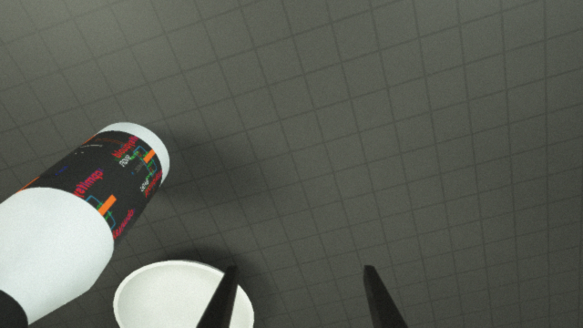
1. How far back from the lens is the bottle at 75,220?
14.7 cm
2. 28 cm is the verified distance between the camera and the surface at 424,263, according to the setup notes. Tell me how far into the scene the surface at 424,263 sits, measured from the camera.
28 cm
